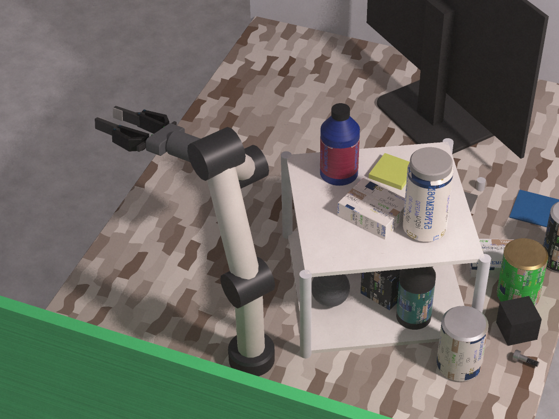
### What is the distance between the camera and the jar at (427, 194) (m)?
I'd estimate 1.75 meters.

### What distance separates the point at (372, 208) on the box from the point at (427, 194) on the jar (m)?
I get 0.12 meters.

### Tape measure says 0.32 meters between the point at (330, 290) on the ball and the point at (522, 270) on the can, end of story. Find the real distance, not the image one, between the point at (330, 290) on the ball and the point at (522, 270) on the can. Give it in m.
Using the given value, 0.32 meters.

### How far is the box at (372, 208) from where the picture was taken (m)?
The camera is 1.84 meters from the box at (372, 208).

